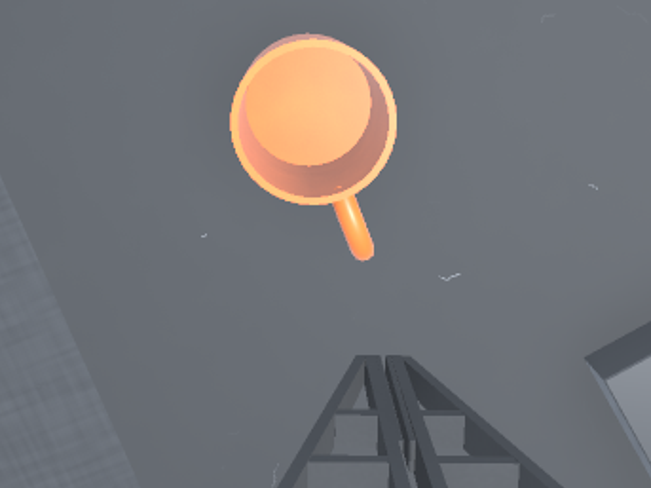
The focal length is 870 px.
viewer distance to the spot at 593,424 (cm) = 46.6
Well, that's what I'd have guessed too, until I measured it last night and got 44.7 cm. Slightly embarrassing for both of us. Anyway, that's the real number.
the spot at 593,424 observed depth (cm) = 44.7
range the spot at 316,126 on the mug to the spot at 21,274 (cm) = 15.8
